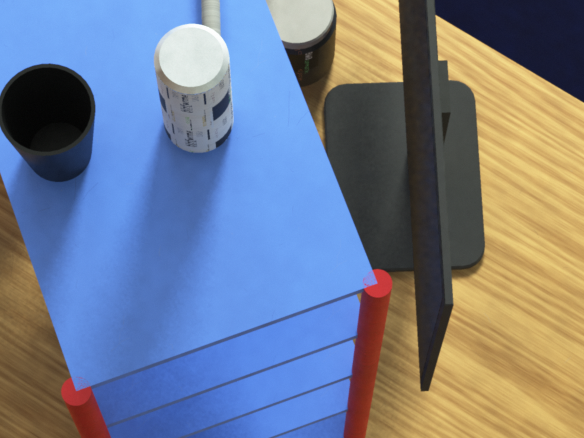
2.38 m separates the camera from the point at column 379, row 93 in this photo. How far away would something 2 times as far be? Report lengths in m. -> 4.76 m
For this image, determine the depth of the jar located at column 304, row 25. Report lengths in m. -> approximately 2.28 m
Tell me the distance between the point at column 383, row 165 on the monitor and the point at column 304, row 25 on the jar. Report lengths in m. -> approximately 0.19 m
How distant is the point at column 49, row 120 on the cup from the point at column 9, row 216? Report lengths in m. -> approximately 0.76 m
